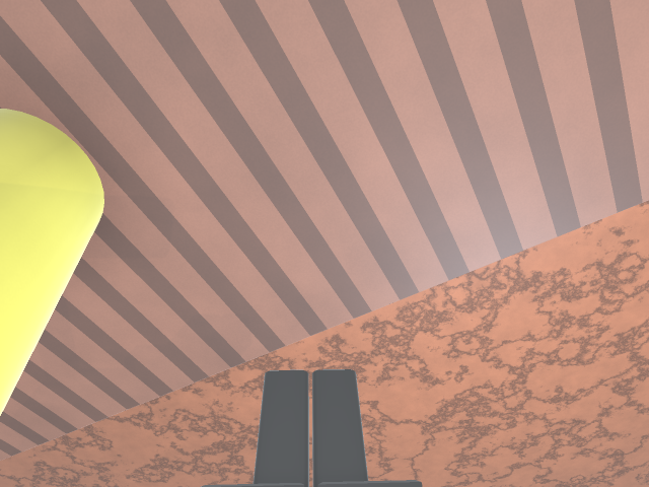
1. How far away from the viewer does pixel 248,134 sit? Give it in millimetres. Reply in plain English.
Roughly 173mm from the viewpoint.
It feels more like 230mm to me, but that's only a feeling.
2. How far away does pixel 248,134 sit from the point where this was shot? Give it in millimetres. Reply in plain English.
Its depth is about 173mm.
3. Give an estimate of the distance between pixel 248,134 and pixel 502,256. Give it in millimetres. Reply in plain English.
It comes to 129mm.
